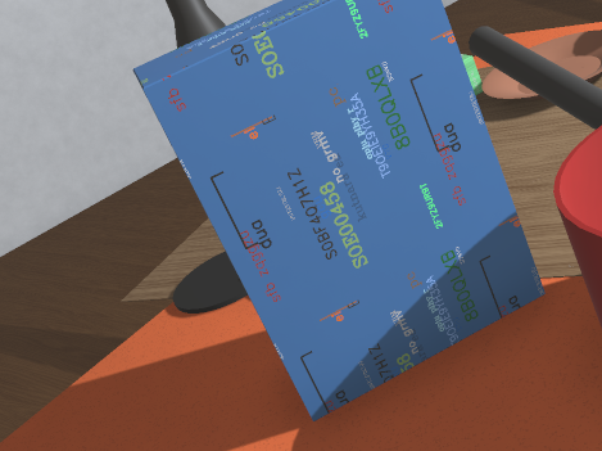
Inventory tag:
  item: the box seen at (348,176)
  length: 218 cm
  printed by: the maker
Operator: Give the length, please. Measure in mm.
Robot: About 218 millimeters, going by the photo. Is 218 cm a typo?
